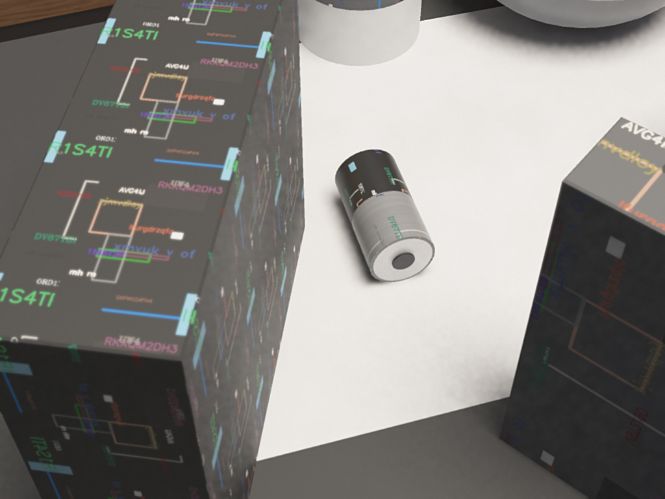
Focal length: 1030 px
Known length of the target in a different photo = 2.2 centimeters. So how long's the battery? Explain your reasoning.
Depth ≈ 50.8 cm
Endpoints: (359, 152), (410, 277)
Size in pixels = √((410 - 359)² + (277 - 152)²) = 135 px
Real size = depth · size in pixels / focal length = 50.8 · 135 / 1030 = 6.7 cm
